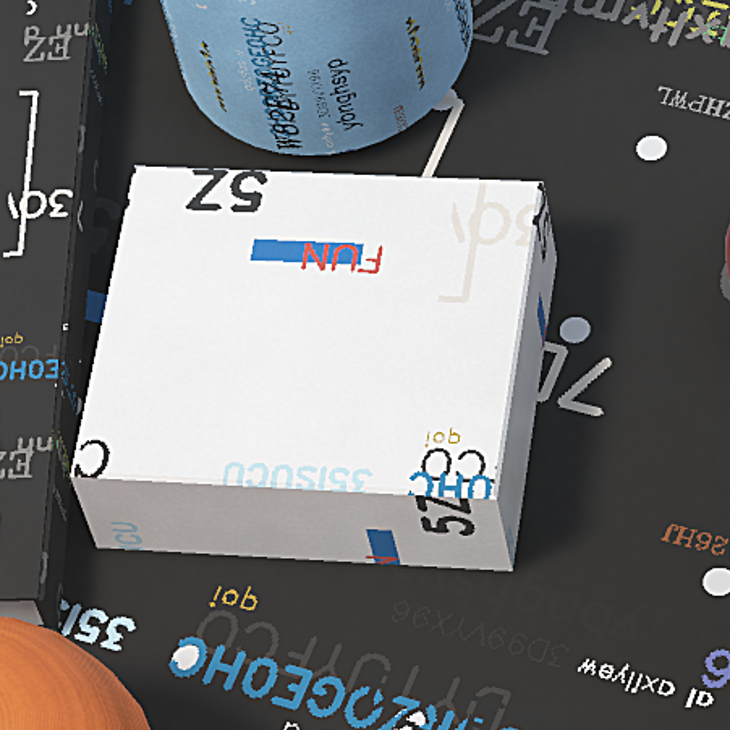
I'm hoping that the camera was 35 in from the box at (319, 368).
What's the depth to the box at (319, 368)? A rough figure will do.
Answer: Its depth is about 32 in.
